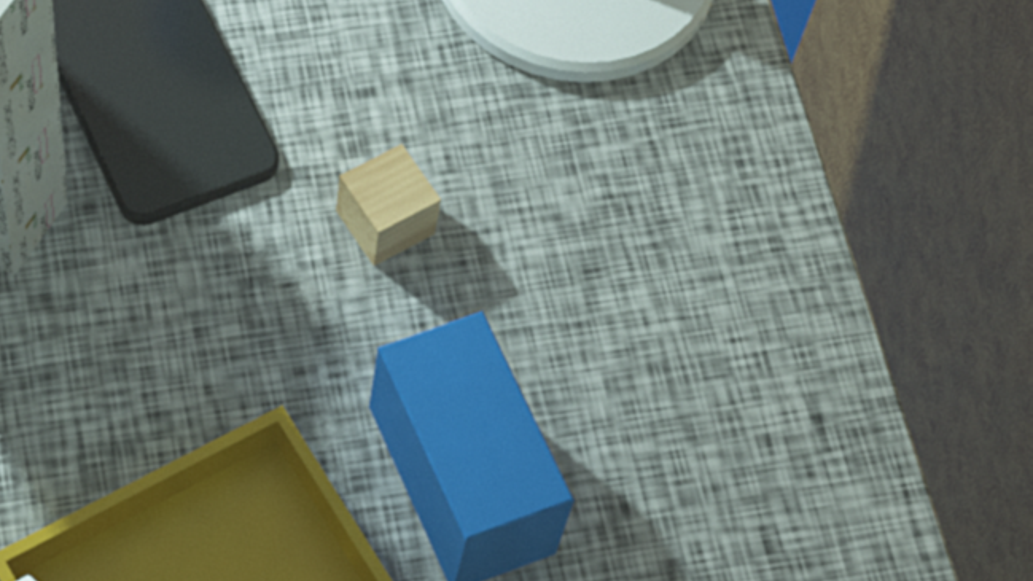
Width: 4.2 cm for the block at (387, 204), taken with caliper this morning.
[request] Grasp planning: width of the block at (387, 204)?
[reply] 4.2 cm
